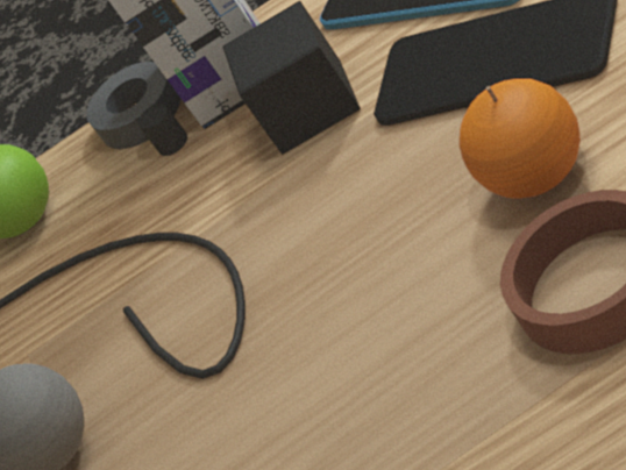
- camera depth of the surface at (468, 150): 1.231 m.
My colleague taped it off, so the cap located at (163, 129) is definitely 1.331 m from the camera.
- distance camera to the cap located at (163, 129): 1.331 m.
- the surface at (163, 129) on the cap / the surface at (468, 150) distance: 0.256 m.
